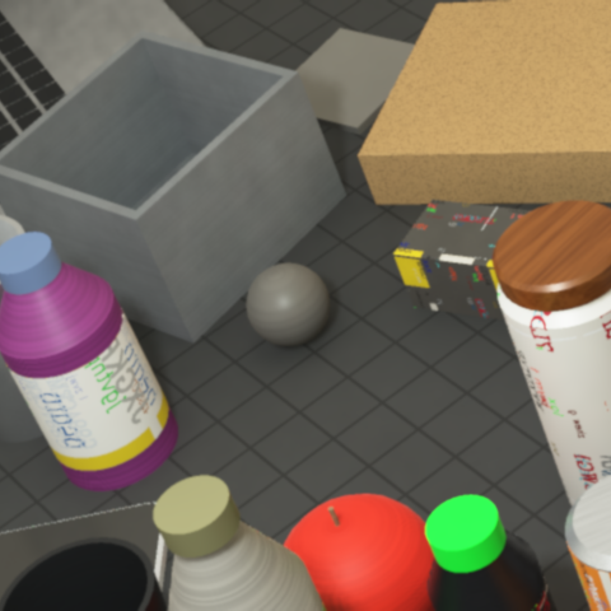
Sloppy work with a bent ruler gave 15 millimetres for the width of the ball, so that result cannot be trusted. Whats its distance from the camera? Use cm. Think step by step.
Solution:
Physical size ≈ 4.2 cm
Edge pixels: (246, 304), (329, 304)
Size in pixels = 329 - 246 = 83 px
Focal length ≈ 2400 px
Depth = focal length · physical size / size in pixels = 2400 · 4.2 / 83 = 121.4 cm
